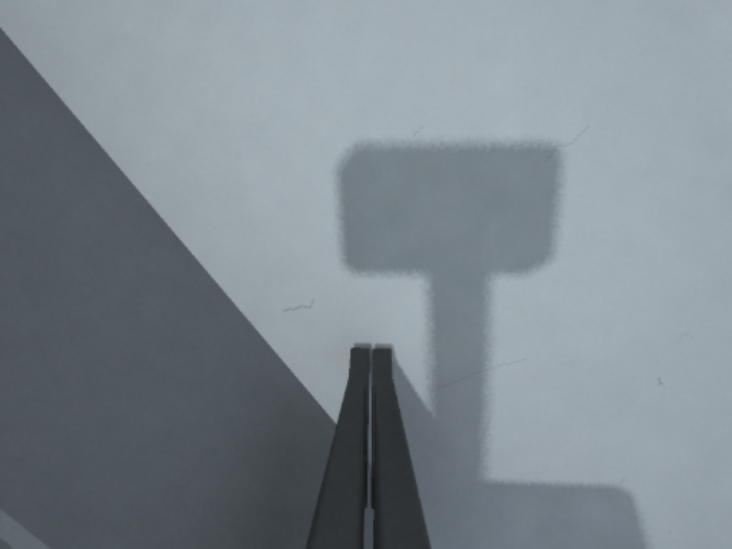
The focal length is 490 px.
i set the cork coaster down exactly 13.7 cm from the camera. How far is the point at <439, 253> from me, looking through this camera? 14.2 cm
